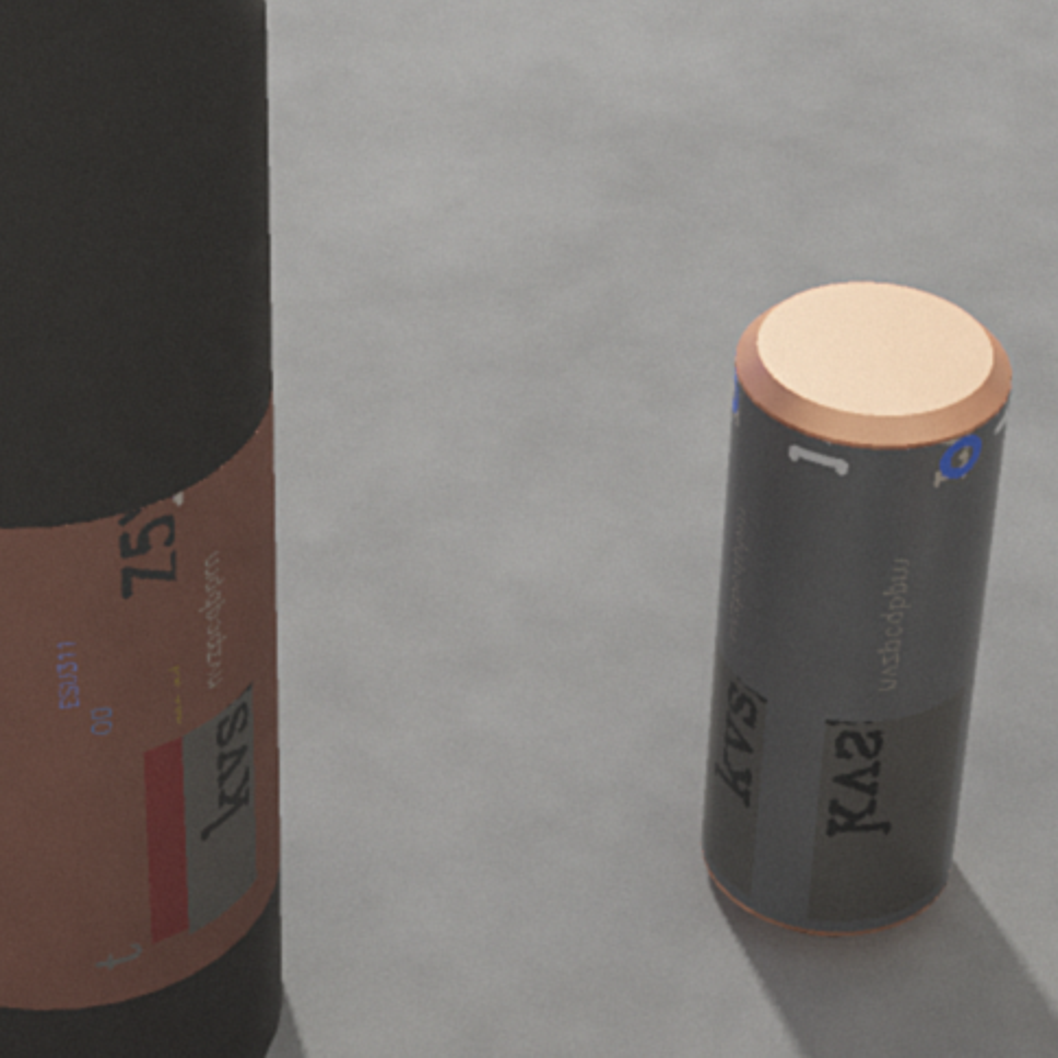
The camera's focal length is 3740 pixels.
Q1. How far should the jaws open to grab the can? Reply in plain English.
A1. roughly 52 millimeters

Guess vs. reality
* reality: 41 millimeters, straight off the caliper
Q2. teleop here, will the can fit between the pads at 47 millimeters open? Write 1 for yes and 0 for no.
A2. 1

